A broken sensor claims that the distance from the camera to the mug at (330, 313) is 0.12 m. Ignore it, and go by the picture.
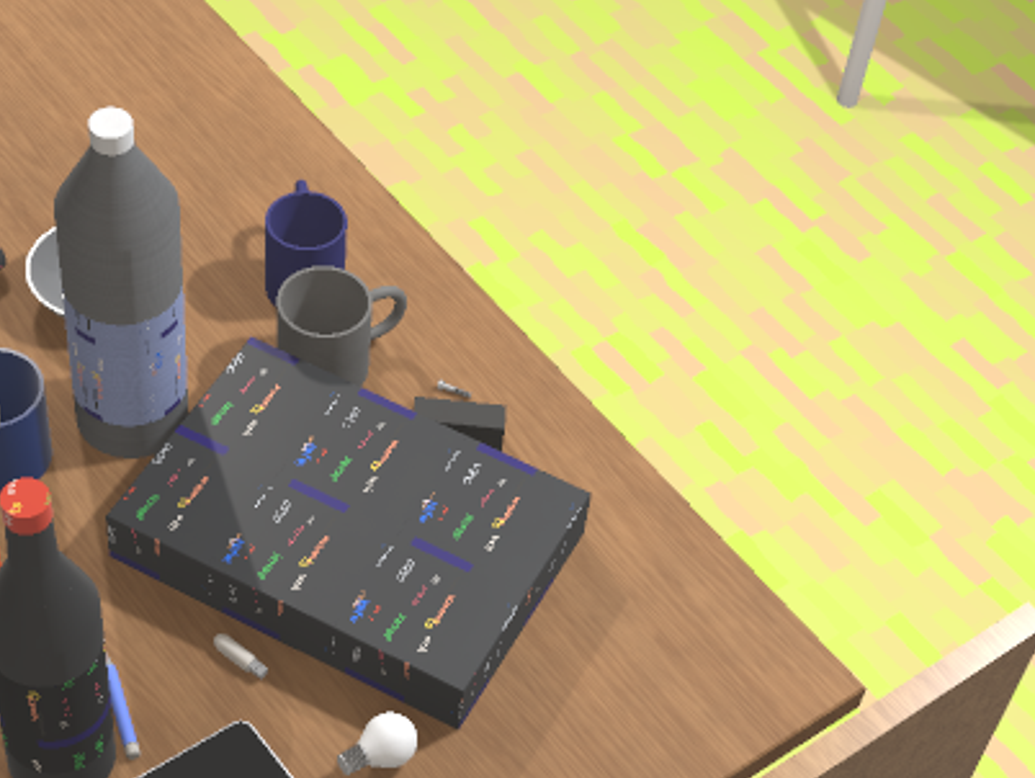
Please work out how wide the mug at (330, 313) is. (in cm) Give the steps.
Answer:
Distance ≈ 176.0 cm
Endpoints: (278, 290), (379, 337)
Apparent span = √((379 − 278)² + (337 − 290)²) = 111 px
Focal length ≈ 2240 px
Actual span = distance × apparent span ÷ focal length = 176.0 × 111 ÷ 2240 = 8.7 cm
